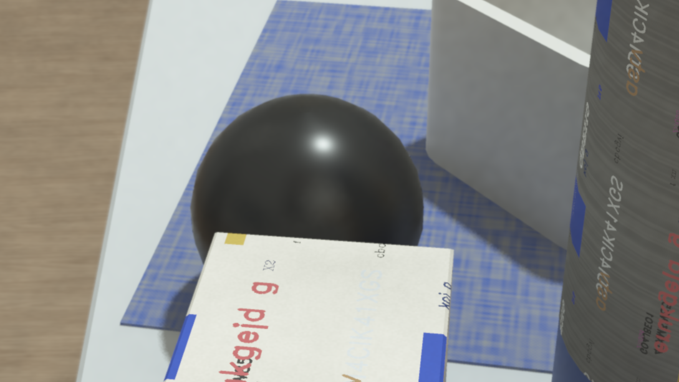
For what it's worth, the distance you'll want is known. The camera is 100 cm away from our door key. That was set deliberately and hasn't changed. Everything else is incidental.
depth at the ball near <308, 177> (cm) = 33
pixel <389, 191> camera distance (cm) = 34
